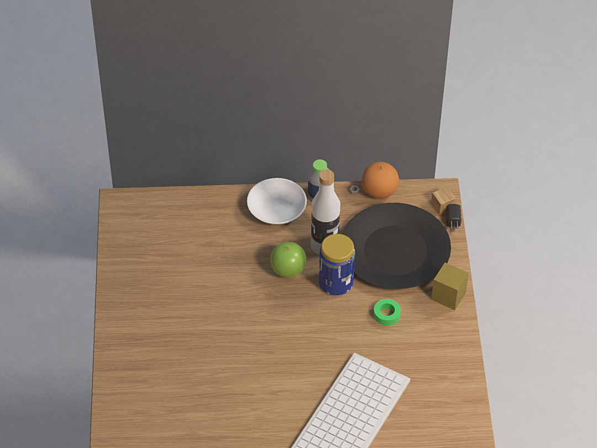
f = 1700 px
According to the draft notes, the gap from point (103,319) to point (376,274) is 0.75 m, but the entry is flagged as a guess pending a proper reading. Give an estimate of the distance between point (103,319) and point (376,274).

It's about 0.59 m.

